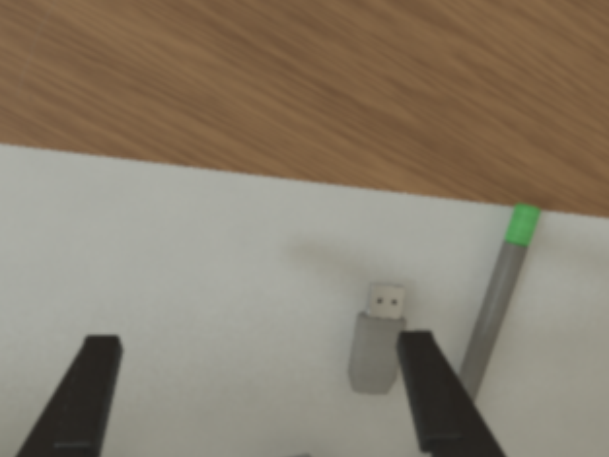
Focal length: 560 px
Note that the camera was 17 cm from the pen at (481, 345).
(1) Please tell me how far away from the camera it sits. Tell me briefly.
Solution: I'll go with the given 17 cm.
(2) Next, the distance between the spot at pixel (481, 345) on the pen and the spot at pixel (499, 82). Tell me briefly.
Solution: It comes to 7.7 cm.
